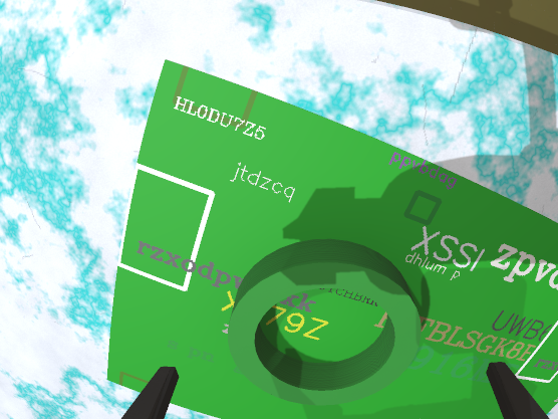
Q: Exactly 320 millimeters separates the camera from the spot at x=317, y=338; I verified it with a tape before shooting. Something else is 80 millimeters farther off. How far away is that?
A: 400 millimeters
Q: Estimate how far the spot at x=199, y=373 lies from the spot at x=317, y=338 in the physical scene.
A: 121 millimeters
